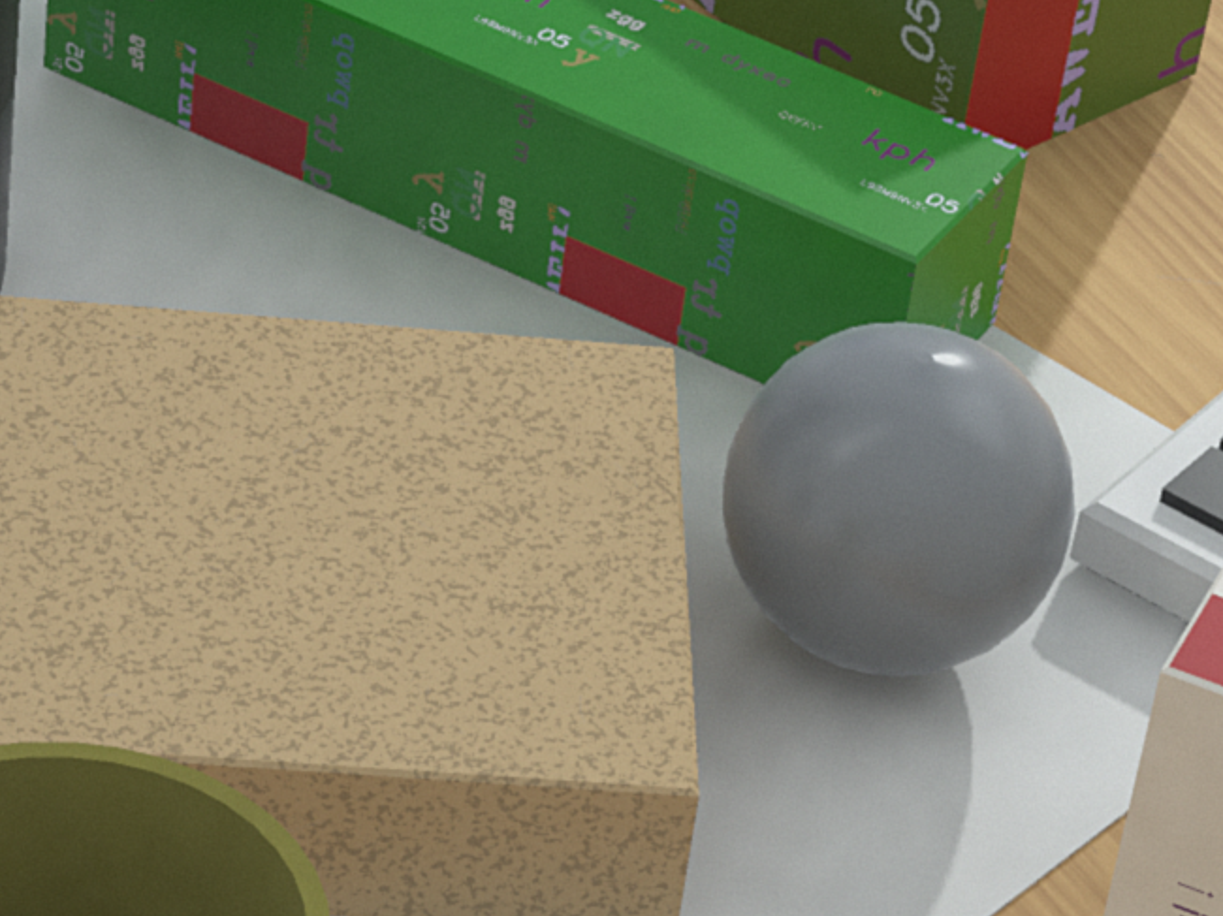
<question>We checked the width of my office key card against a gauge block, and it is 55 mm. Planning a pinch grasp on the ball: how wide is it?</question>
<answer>55 mm, roughly.</answer>
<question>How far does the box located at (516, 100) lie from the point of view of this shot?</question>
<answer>Roughly 912 mm.</answer>
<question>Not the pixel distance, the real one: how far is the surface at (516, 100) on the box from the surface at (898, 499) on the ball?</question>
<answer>Roughly 129 mm in a straight line.</answer>
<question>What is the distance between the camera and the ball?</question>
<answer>The camera is 826 mm from the ball.</answer>
